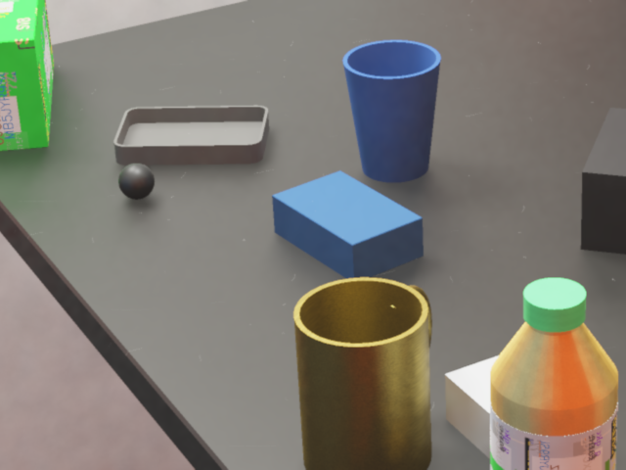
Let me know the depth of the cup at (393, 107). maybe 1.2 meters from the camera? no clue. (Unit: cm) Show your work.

True span ≈ 5.9 cm
Endpoints: (352, 111), (434, 111)
Apparent span = 434 - 352 = 82 px
Focal length ≈ 1850 px
Depth = focal length · true span / apparent span = 1850 · 5.9 / 82 = 133.1 cm
